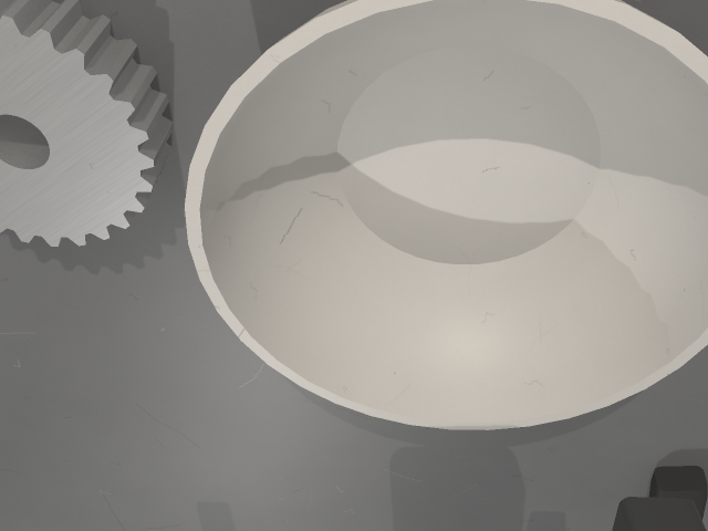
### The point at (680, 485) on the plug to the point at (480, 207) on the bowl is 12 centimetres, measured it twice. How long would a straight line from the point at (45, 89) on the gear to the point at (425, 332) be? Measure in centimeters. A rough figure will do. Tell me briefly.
I get 10 centimetres.

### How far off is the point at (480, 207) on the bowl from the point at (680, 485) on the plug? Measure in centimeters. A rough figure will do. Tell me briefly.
I get 12 centimetres.

